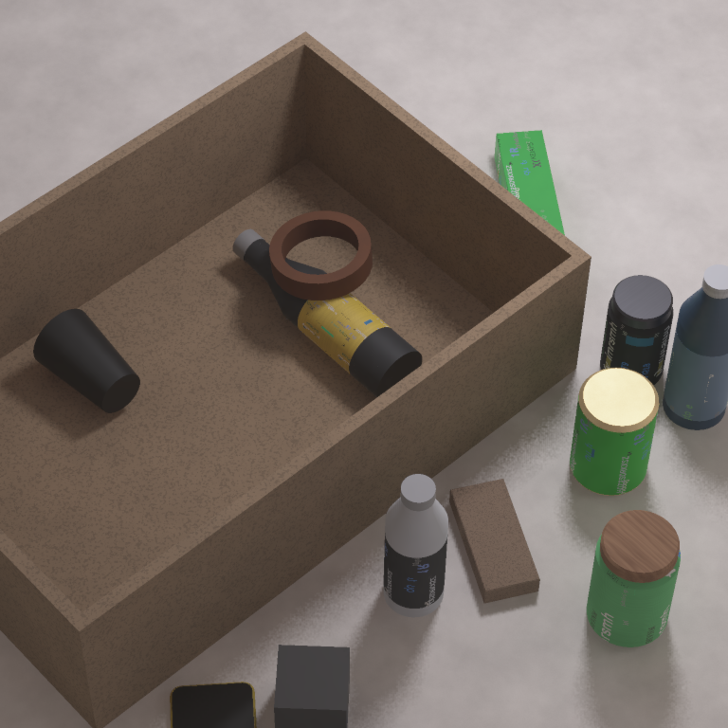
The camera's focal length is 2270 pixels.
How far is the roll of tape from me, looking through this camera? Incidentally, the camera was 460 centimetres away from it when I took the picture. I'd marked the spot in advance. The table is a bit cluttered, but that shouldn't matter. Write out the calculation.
Depth = 460.0 cm (given)
Answer: 460.0 cm
